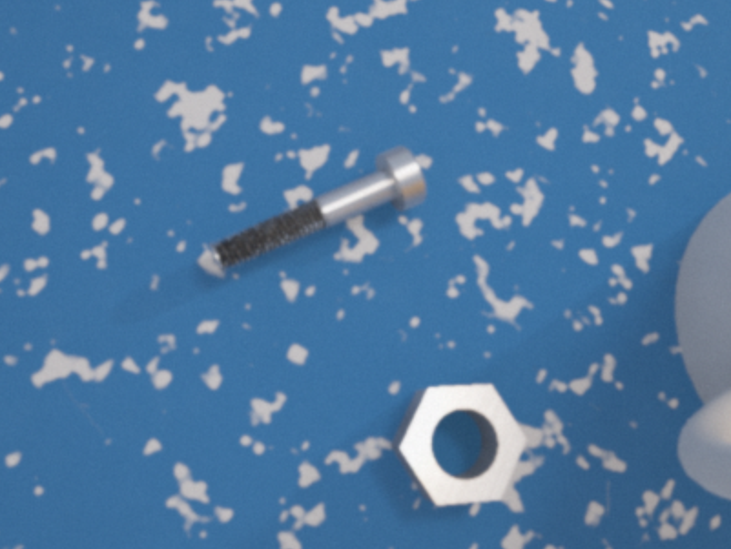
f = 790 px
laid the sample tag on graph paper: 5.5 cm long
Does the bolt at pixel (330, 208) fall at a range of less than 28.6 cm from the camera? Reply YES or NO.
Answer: YES
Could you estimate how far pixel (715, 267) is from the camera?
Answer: 19.3 cm
